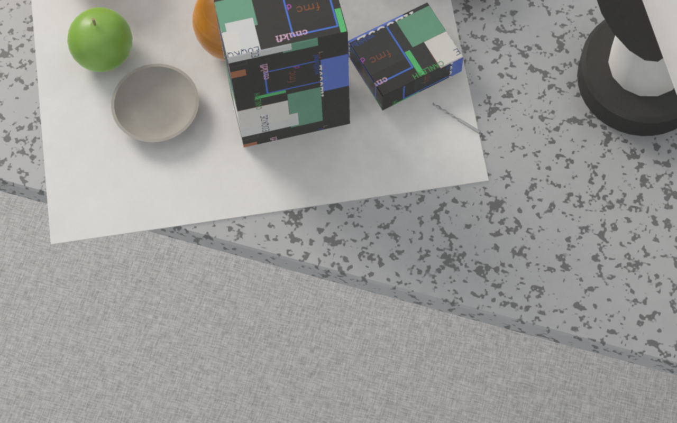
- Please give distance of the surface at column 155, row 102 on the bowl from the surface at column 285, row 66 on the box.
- 0.6 feet
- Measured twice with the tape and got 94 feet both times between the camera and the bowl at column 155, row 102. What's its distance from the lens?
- It looks closer to 4.5 feet, so I'd double-check that 94 feet.
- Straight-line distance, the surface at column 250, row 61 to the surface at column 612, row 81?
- 1.1 feet
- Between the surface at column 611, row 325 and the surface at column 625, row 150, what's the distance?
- 0.6 feet
